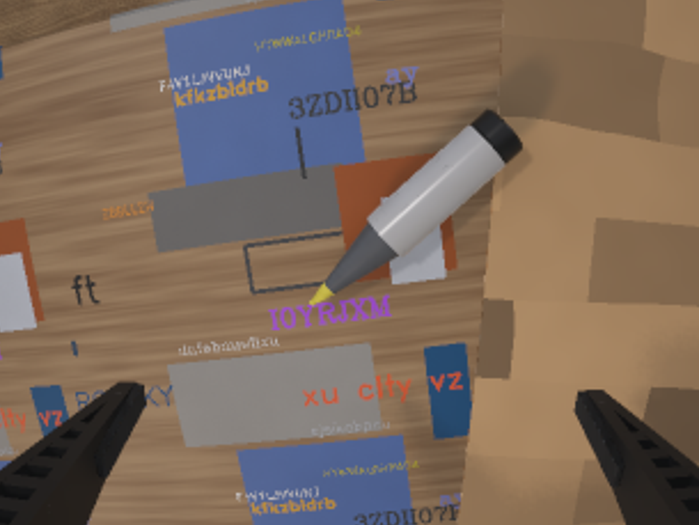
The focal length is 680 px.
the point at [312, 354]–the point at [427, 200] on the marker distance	7.6 cm
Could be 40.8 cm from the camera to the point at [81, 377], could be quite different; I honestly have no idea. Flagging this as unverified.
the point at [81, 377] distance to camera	26.4 cm
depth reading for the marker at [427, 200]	22.3 cm
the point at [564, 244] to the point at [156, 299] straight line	15.6 cm
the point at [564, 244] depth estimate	24.1 cm
